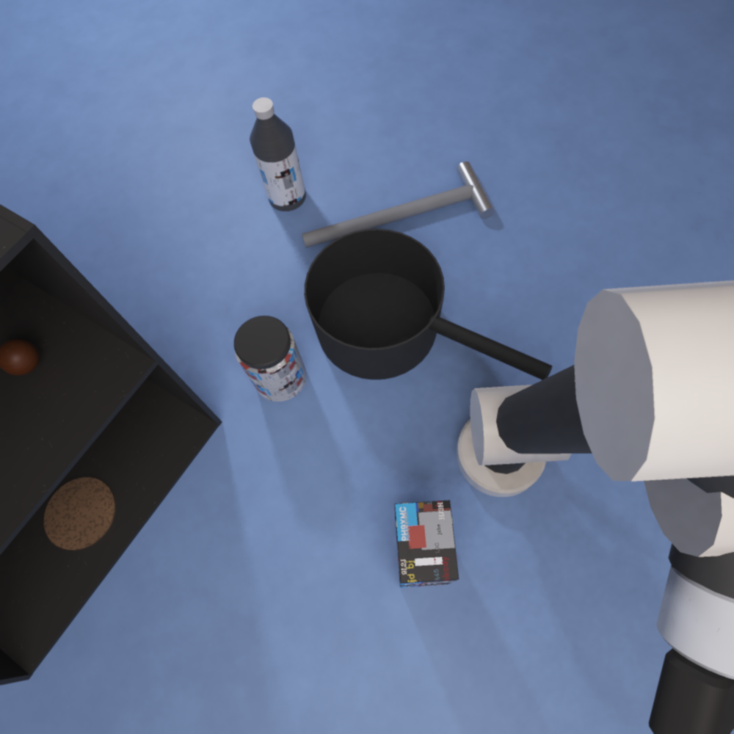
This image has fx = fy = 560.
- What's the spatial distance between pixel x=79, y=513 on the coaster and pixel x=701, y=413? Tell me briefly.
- I'd say 31.6 inches.
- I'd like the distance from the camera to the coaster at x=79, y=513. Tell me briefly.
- Depth: 30.9 inches.
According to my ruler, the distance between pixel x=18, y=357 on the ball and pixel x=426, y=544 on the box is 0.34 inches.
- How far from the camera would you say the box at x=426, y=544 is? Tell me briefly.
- The box at x=426, y=544 sits about 23.5 inches away.
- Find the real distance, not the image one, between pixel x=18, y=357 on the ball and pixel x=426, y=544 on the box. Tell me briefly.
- It looks closer to 18.8 inches, so I'd double-check that 0.34 inches.
